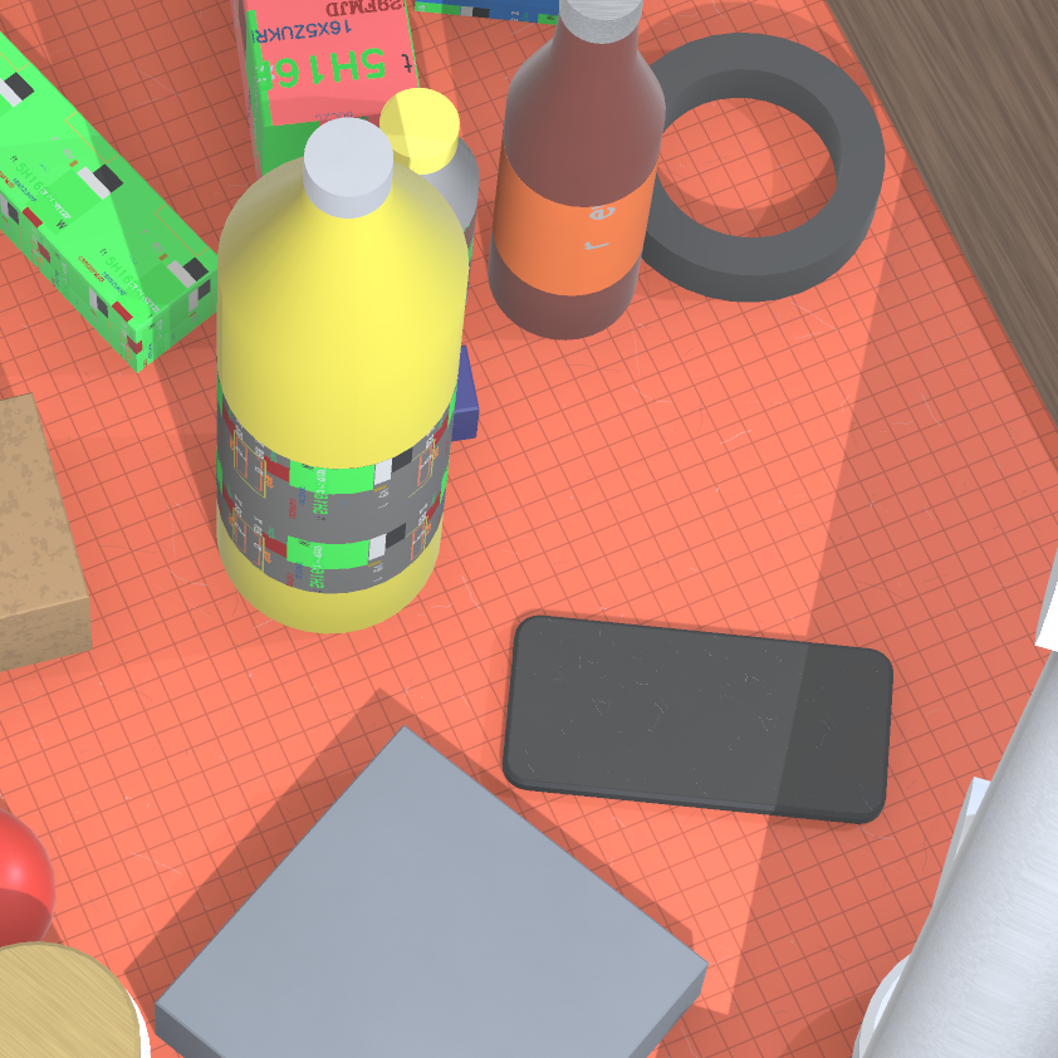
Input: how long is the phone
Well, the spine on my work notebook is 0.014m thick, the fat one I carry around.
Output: 0.15m
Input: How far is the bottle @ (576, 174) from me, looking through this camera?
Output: 1.88m
